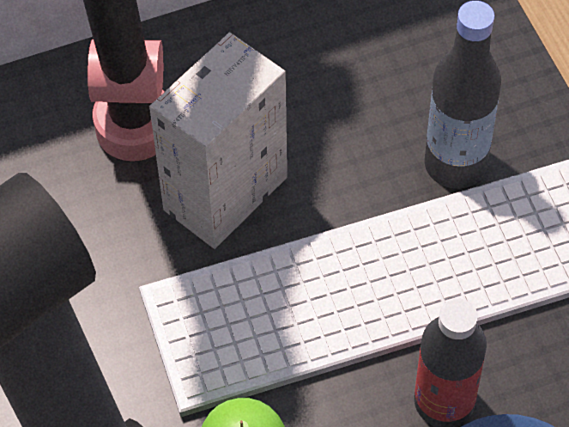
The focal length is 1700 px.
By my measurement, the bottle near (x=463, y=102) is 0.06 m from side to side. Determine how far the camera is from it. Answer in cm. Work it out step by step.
Physical span = 6.0 cm (given)
Opposite edges: (431, 90), (498, 98)
Span in the image = sqrt((498 - 431)^2 + (98 - 90)^2) = 67 px
Depth = focal length * physical span / span in the image = 1700 * 6.0 / 67 = 152.2 cm
